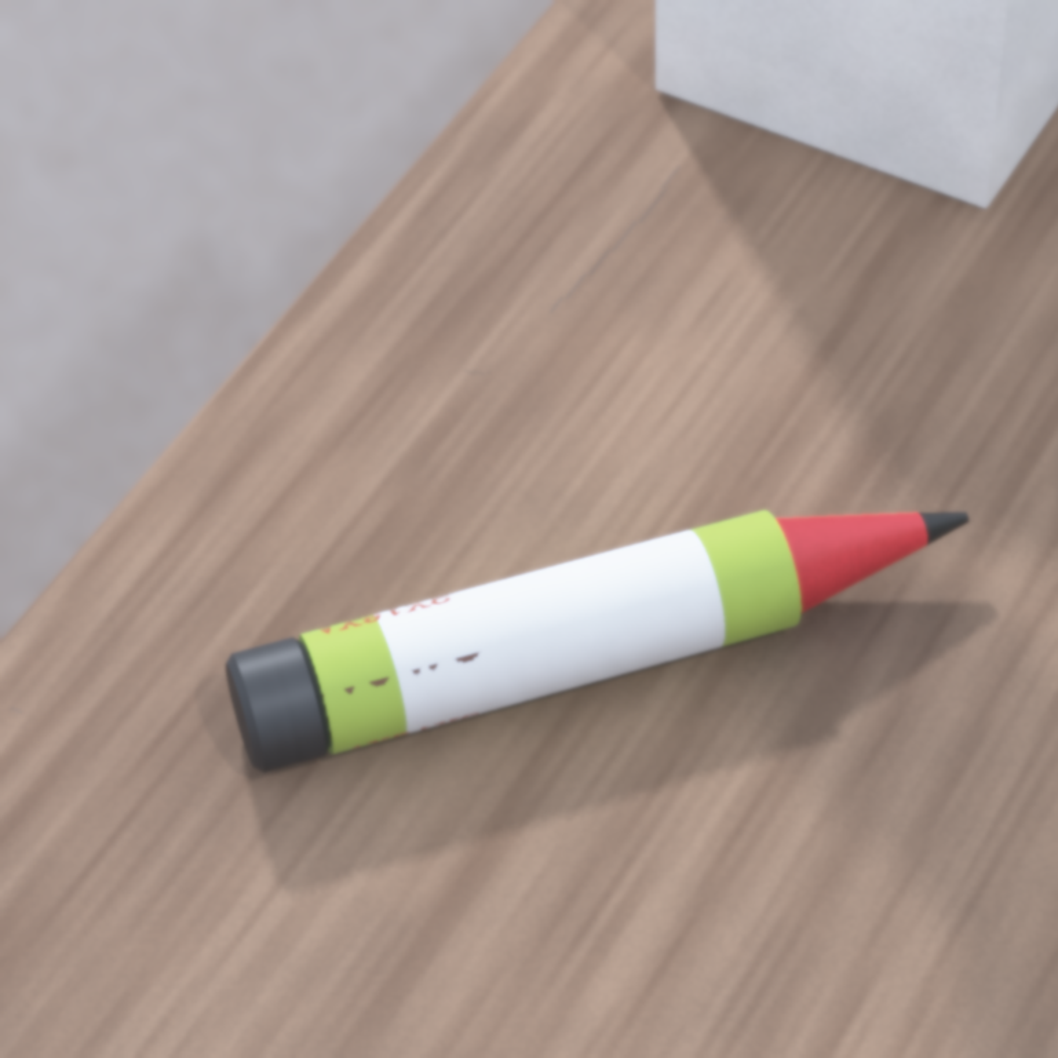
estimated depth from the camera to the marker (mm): 408
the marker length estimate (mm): 100
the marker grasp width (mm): 15
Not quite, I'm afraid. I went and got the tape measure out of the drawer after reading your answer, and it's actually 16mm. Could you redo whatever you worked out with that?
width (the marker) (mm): 16
